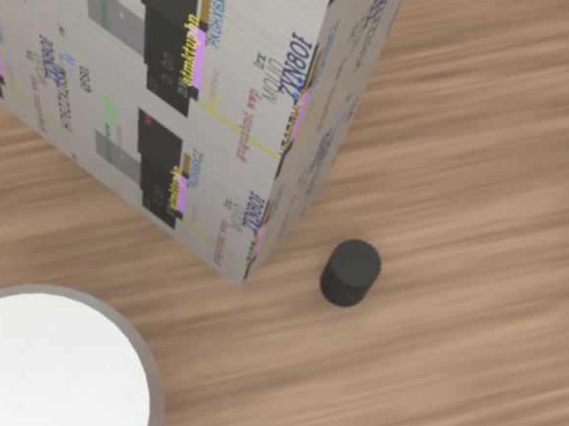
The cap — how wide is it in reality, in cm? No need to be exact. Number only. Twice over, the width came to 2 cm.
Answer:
2
